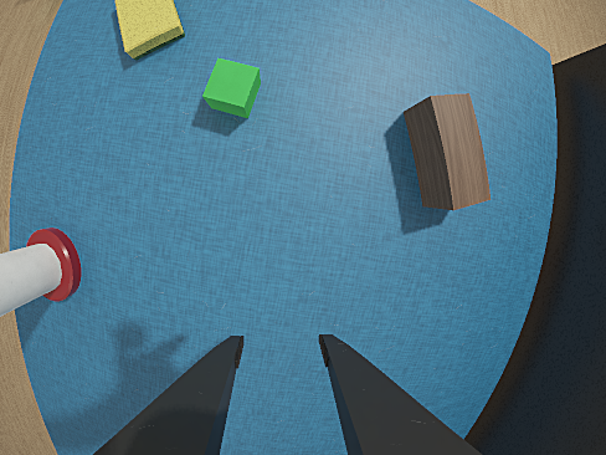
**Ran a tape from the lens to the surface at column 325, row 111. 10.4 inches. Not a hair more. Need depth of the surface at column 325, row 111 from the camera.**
10.4 inches

